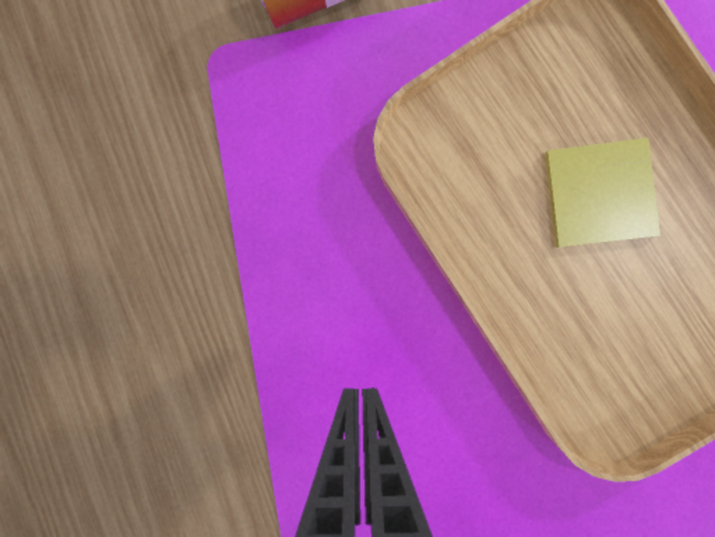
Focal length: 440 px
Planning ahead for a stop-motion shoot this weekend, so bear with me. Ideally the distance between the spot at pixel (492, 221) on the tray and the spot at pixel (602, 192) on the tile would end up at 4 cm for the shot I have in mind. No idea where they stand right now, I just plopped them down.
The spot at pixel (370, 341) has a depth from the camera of 24 cm.
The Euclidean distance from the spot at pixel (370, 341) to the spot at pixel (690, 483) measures 18 cm.
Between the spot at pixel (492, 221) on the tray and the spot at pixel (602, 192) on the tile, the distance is 6 cm.
